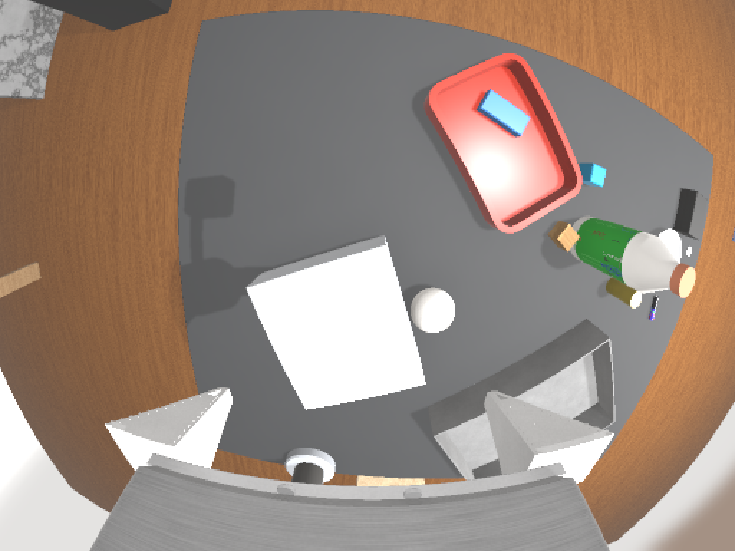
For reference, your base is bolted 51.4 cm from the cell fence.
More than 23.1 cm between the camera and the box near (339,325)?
Yep.
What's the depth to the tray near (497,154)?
31.5 cm.
